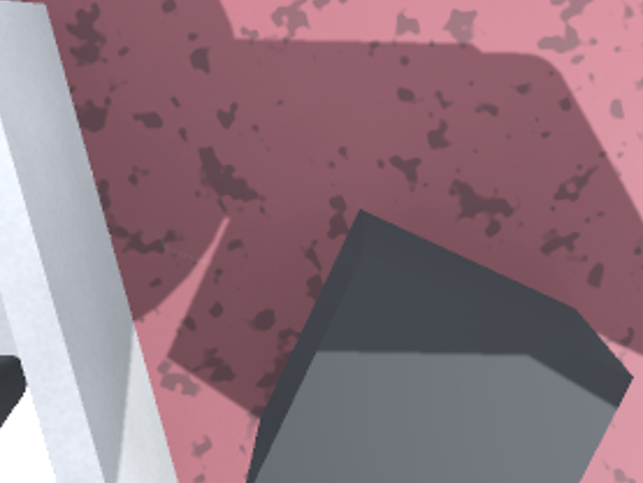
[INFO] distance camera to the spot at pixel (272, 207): 0.16 m
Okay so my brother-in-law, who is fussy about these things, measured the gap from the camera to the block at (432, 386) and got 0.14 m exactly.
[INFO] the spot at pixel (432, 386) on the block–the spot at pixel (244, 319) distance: 0.04 m
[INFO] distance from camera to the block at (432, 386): 0.14 m
